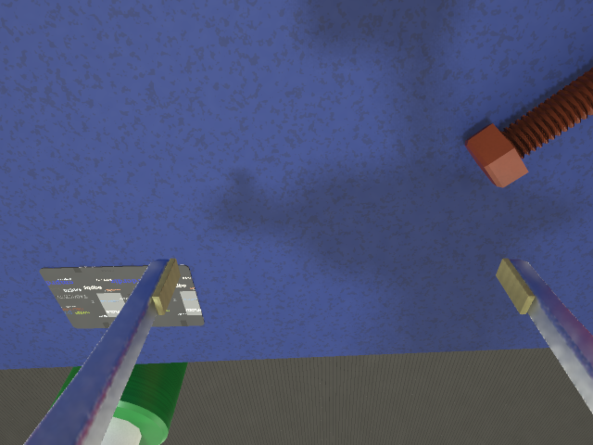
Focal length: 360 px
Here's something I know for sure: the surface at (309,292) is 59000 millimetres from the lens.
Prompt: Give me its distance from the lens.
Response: That 59000 millimetres doesn't fit this picture. I'd estimate 223 millimetres.

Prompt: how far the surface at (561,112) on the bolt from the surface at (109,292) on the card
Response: 248 millimetres

